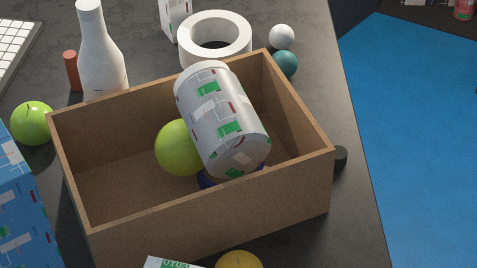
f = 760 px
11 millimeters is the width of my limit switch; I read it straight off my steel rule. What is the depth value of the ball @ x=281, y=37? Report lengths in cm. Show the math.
Real span: about 3.9 cm
Edges: (268, 37), (294, 37)
Span in the image = 294 - 268 = 26 px
Distance from the camera = focal length * real span / span in the image = 760 * 3.9 / 26 = 114.0 cm
